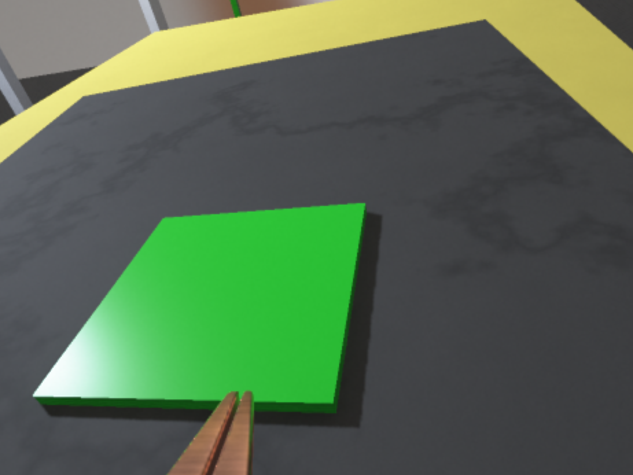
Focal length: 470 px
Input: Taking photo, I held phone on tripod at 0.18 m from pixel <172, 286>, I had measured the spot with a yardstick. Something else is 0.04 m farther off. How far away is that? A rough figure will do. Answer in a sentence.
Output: It works out to 0.22 m.
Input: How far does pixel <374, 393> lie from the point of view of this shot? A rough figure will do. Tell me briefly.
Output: 0.13 m.
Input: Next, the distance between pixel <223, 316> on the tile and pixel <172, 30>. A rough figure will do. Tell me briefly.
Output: Straight line: 0.6 m.
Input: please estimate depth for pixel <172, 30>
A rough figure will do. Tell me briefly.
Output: Depth: 0.65 m.
